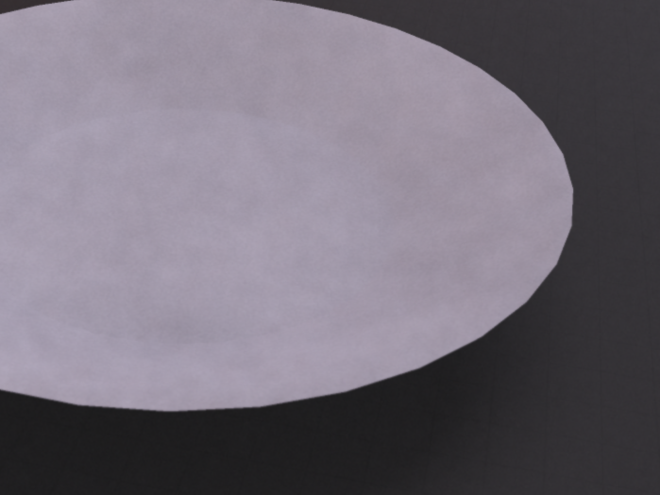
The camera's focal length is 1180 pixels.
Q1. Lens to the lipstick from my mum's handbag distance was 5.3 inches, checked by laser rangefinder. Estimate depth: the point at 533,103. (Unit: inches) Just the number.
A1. 13.3

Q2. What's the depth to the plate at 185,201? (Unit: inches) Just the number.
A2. 10.9

